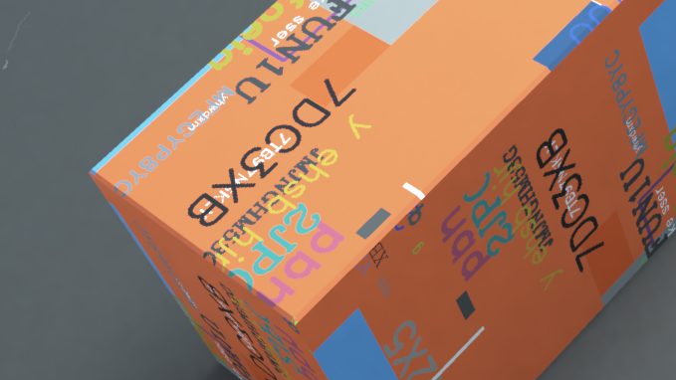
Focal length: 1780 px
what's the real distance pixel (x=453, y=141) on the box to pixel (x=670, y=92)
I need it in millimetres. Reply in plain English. About 60 mm, straight-line.
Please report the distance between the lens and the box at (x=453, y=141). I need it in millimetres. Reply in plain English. About 335 mm from the camera.
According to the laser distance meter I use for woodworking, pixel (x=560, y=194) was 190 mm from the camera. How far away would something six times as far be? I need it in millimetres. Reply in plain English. That would be 1140 mm.
